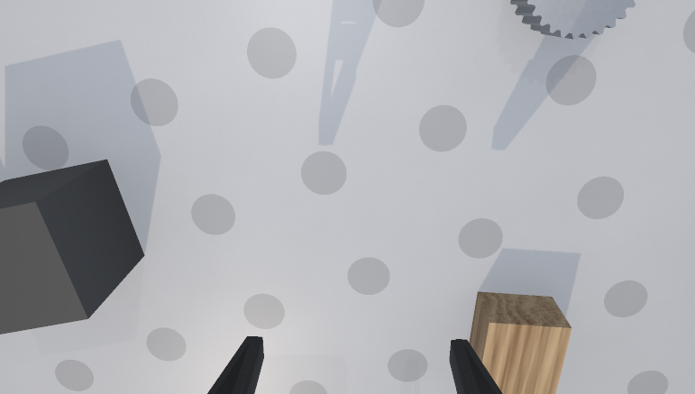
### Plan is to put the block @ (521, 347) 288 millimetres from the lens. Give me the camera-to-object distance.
I'd estimate 164 millimetres.

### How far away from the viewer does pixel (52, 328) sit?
That's 191 millimetres.

